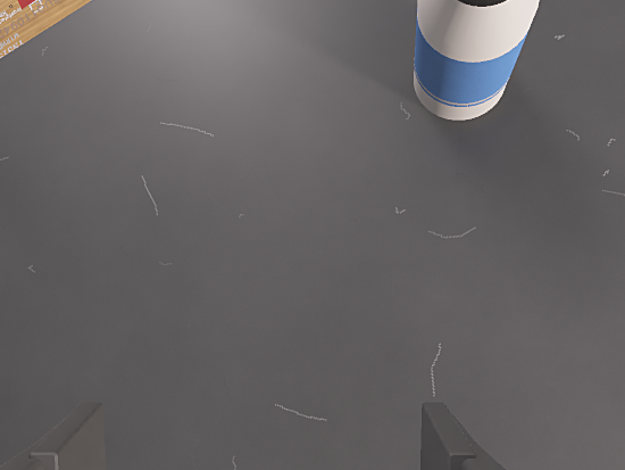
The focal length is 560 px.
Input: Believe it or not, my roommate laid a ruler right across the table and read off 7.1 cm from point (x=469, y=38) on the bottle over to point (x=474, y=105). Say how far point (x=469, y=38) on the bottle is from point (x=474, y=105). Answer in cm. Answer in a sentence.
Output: The distance from point (x=469, y=38) on the bottle to point (x=474, y=105) is 7.1 cm.
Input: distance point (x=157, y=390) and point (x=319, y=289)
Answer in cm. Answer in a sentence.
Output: Point (x=157, y=390) and point (x=319, y=289) are 12 cm apart.
